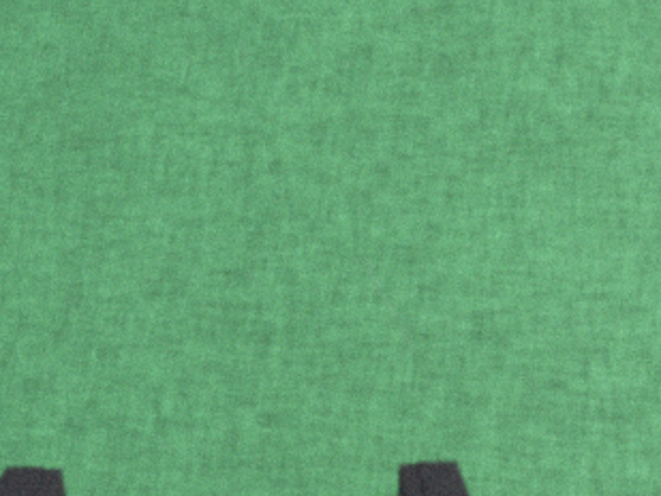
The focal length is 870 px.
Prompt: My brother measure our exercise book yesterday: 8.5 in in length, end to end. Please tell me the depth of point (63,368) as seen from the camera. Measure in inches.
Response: Roughly 14 in.

